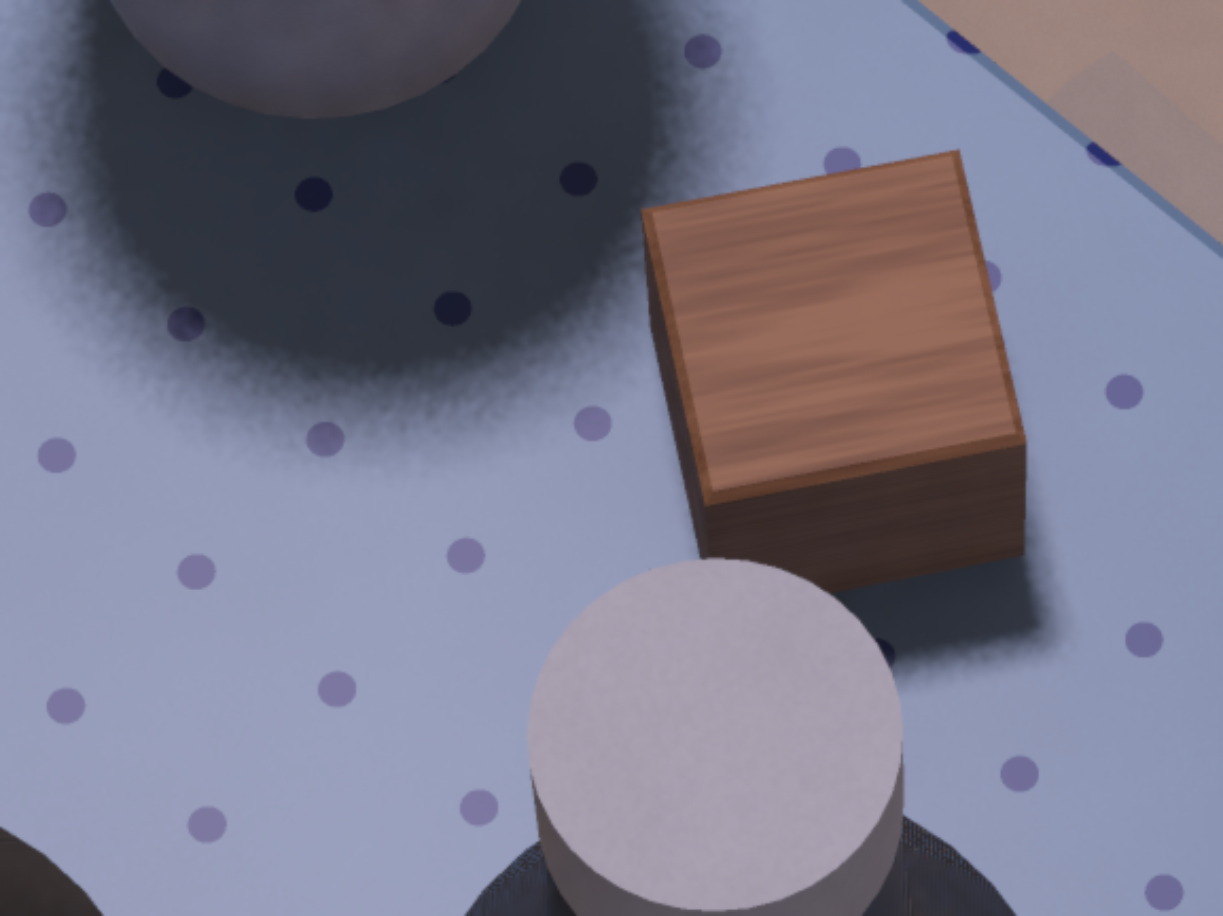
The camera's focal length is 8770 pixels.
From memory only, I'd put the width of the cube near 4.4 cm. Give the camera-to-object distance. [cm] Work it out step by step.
Real span ≈ 3.6 cm
Edges: (671, 413), (1004, 349)
Span in the image = √((1004 − 671)² + (413 − 349)²) = 339 px
Distance from the camera = focal length × real span / span in the image = 8770 × 3.6 / 339 = 93.1 cm
